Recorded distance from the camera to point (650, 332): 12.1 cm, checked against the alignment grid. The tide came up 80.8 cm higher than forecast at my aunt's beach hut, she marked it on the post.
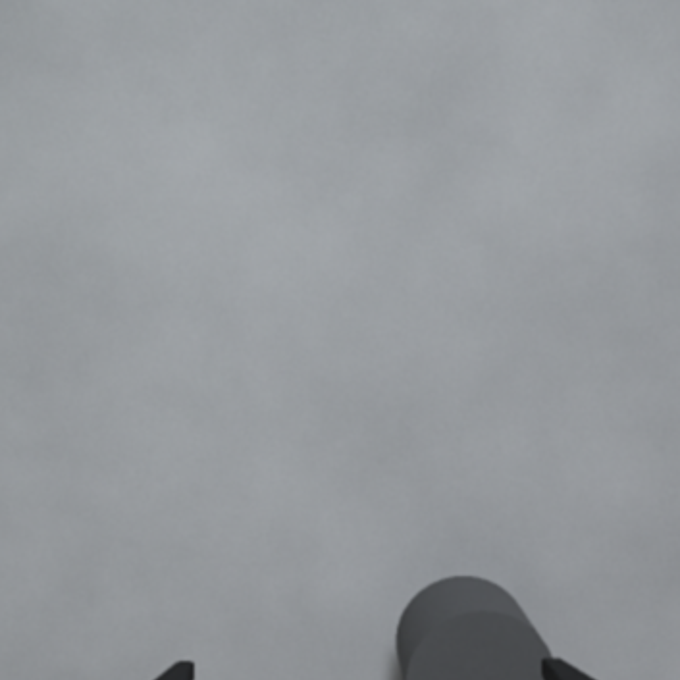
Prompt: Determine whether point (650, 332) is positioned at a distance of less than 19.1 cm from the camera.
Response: Yes

